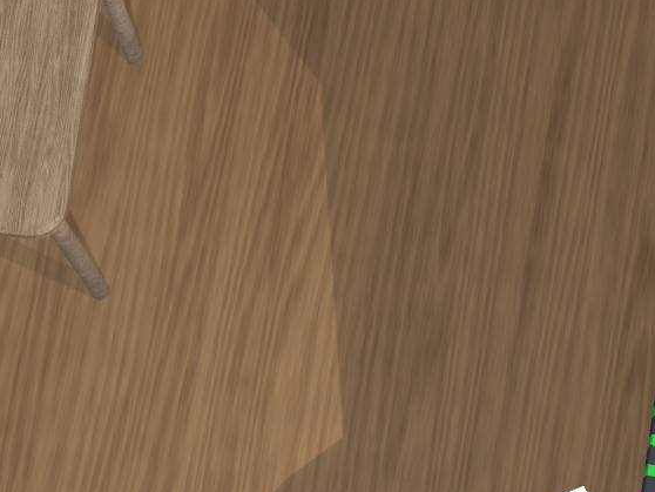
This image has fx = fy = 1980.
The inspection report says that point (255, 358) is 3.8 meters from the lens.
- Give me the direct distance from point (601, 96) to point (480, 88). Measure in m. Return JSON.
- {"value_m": 0.24}
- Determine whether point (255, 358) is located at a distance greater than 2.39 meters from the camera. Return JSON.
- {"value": true}
